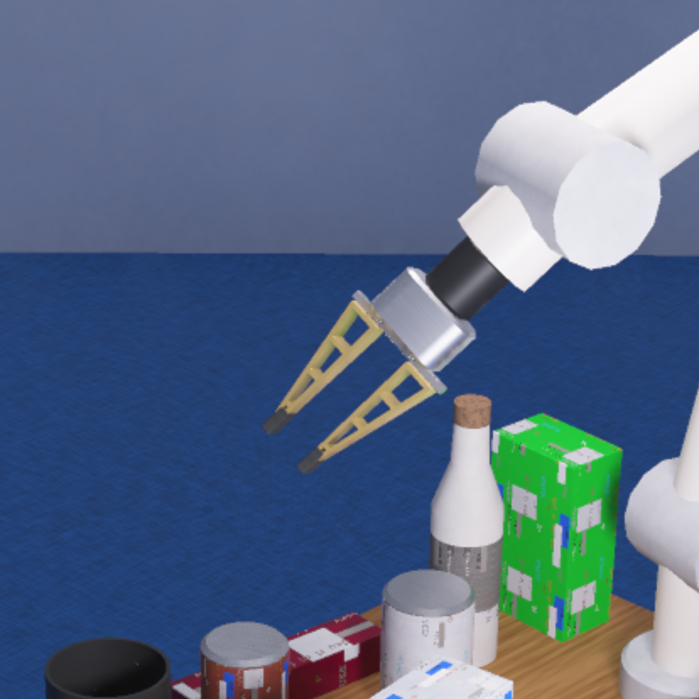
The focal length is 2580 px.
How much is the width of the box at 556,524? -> 10 cm
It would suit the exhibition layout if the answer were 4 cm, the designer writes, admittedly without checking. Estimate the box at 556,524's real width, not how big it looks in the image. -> 10 cm
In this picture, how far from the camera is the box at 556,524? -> 216 cm
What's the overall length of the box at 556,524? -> 18 cm
